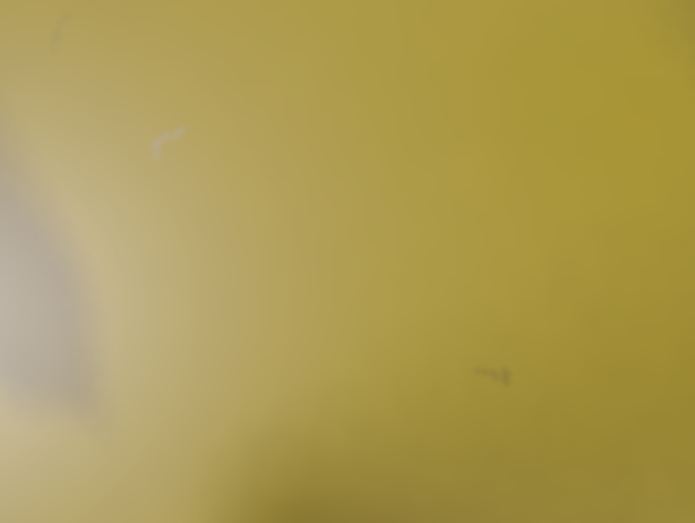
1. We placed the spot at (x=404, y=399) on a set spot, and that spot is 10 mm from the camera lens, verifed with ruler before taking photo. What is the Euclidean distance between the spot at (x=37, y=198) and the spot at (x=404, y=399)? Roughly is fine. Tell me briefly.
4cm or so.
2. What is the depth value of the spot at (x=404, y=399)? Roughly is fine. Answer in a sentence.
10 mm can't be right. It looks like about 10cm.
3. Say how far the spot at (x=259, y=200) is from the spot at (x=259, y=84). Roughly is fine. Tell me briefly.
1cm
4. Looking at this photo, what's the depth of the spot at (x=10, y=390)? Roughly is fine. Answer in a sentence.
The spot at (x=10, y=390) sits about 11cm away.
